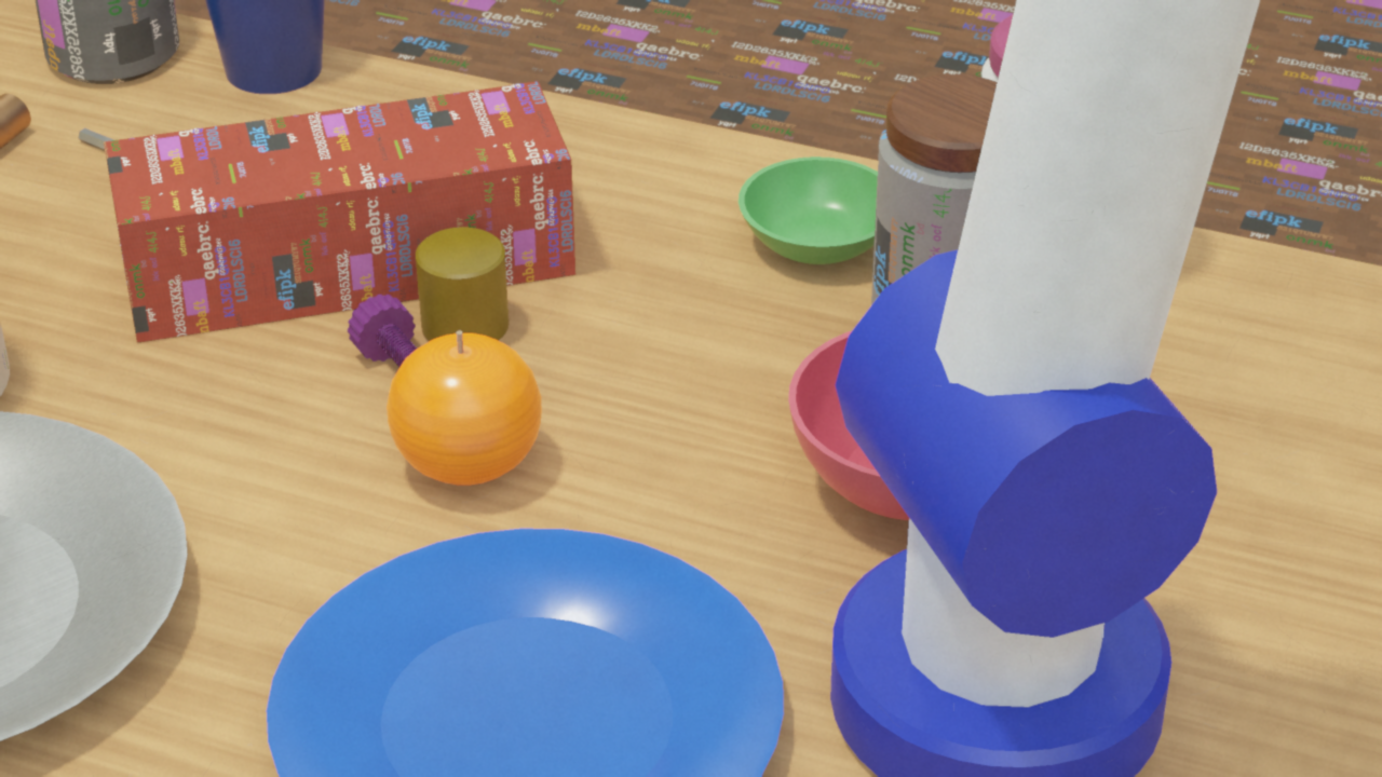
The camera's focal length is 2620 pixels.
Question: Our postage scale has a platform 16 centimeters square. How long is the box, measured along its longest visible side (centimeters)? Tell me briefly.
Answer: Around 20.6 centimeters long.

